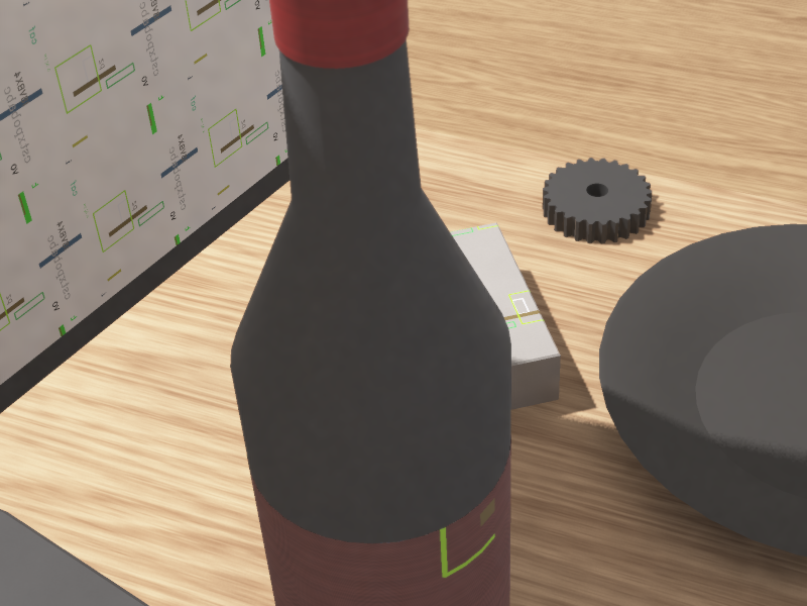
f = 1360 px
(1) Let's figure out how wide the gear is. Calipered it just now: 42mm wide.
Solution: That's given as 42mm.
